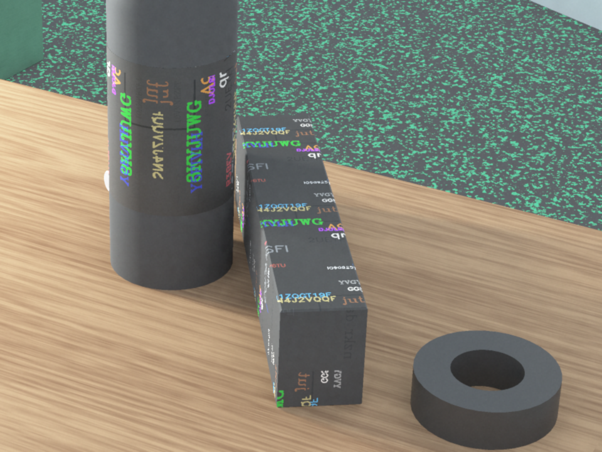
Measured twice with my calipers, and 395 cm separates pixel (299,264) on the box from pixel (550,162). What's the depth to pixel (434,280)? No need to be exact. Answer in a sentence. It's 112 cm away.
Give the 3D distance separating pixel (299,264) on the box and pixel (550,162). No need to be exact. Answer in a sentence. The stated value is 395 cm.
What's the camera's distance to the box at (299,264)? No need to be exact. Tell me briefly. Depth: 100 cm.
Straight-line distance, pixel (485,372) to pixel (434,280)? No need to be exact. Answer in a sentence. It comes to 12 cm.
